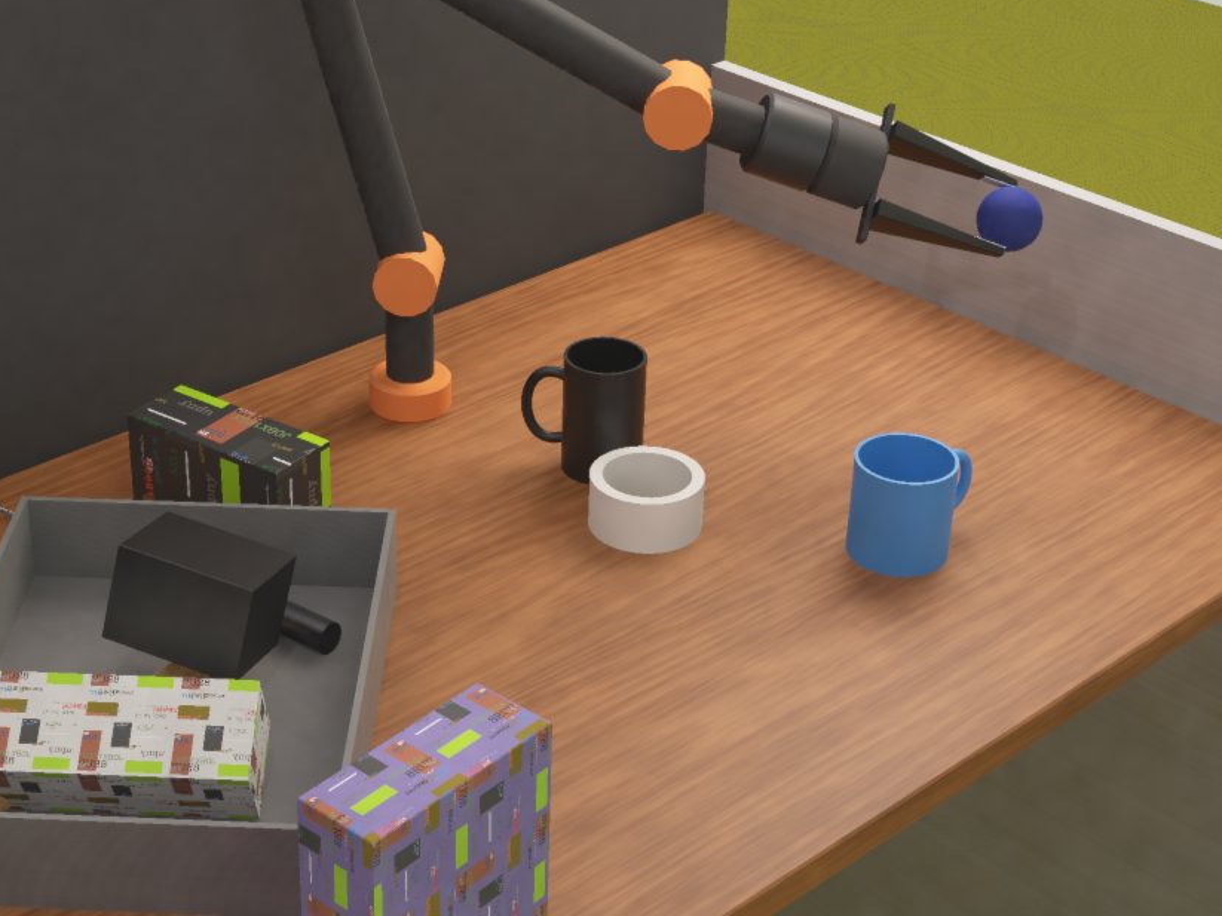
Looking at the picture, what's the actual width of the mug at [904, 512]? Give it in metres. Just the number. 0.08
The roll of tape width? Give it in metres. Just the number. 0.09
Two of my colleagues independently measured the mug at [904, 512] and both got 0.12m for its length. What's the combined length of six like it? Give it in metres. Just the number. 0.72
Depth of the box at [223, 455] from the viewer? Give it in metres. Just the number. 1.8
